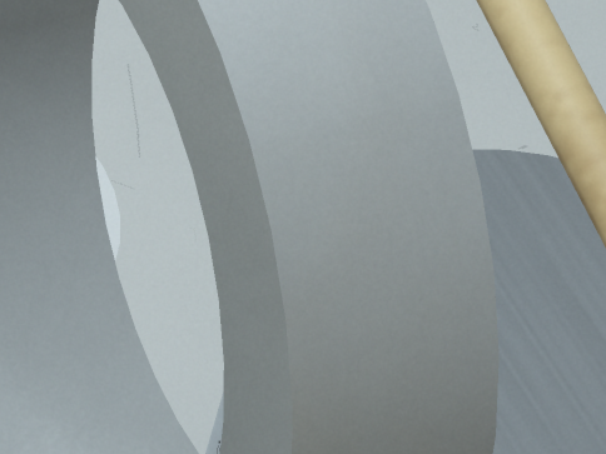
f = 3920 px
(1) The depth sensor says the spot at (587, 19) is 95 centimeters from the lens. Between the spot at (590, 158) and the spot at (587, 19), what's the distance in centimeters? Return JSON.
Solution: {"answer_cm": 51.7}
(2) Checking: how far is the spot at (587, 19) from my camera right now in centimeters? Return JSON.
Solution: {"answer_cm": 95}
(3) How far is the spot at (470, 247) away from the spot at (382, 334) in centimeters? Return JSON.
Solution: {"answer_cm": 1.5}
